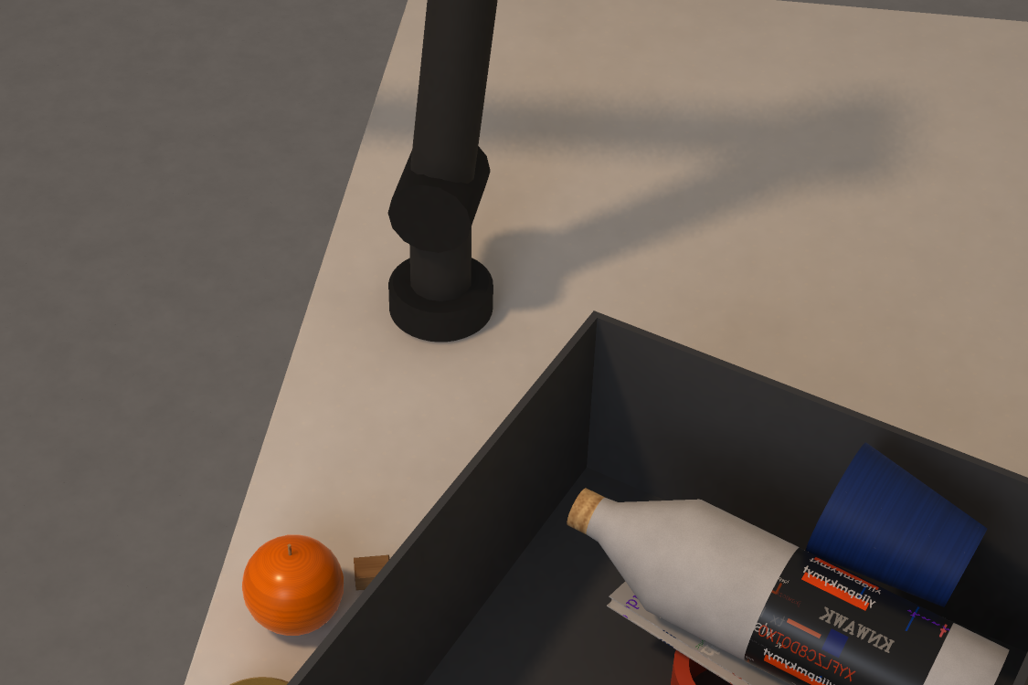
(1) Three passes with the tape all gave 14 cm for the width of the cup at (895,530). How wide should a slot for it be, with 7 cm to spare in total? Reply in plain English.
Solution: That comes to 21 cm.
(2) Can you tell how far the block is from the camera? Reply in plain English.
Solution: Depth: 192.2 cm.
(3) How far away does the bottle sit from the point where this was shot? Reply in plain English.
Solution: That's 166.2 cm.
